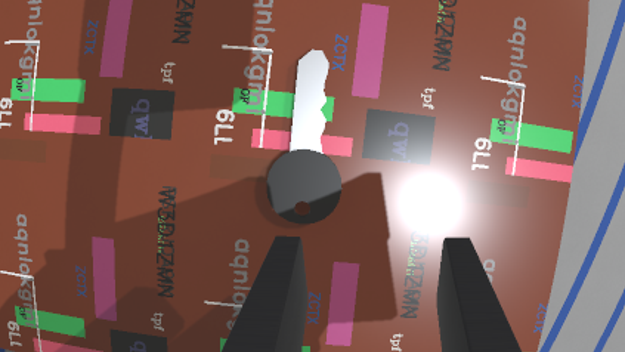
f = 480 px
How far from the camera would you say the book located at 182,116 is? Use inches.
4.6 inches
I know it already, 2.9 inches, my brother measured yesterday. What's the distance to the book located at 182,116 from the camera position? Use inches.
2.9 inches
